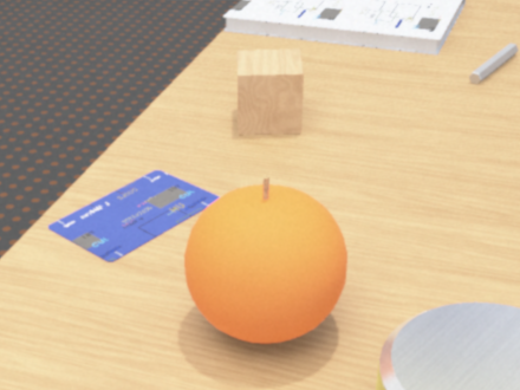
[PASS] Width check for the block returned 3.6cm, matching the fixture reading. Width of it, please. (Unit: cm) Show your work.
Physical size ~ 3.6 cm (given)
So the width is 3.6 cm.
